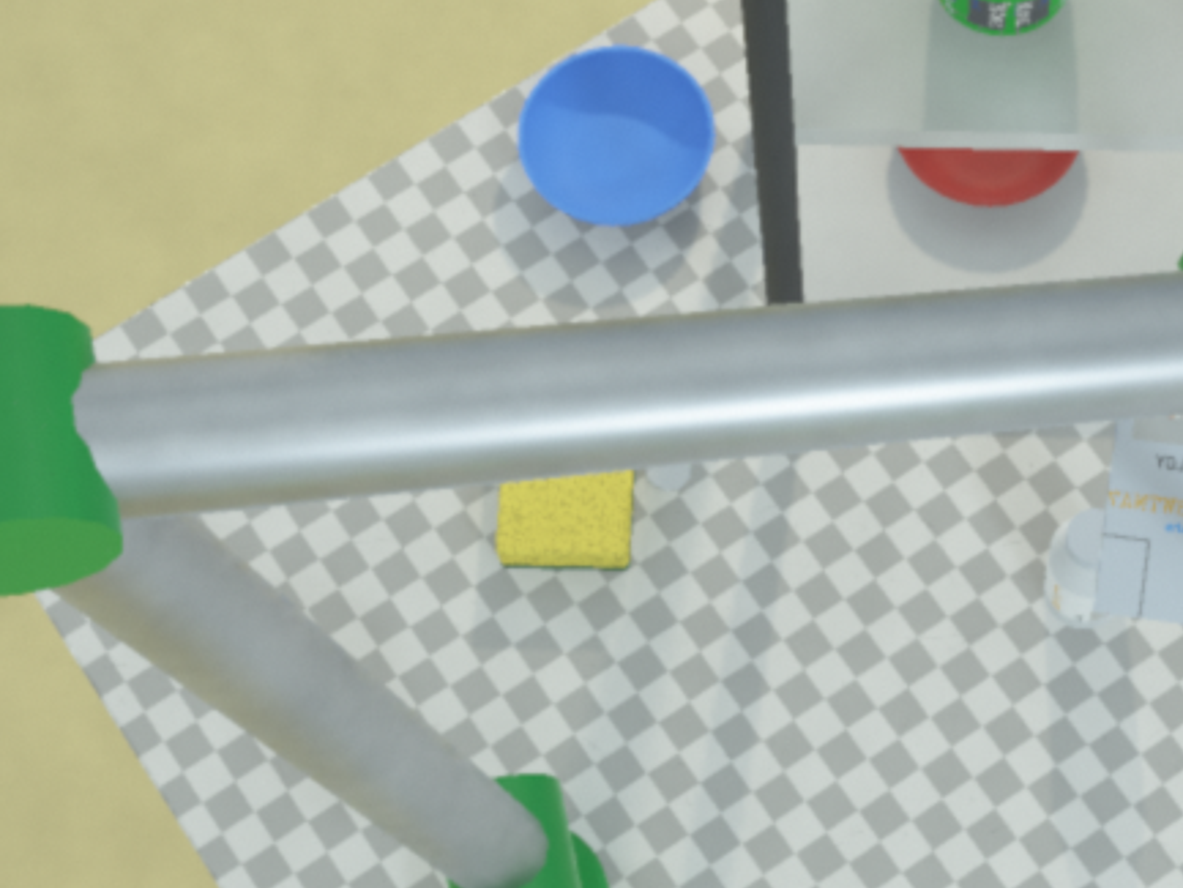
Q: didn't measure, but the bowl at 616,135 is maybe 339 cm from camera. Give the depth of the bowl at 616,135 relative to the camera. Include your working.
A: True size ~ 11.4 cm
Endpoints: (517, 136), (714, 136)
Apparent size = 714 - 517 = 197 px
Focal length ~ 3120 px
Distance = focal length * true size / apparent size = 3120 * 11.4 / 197 = 180.5 cm
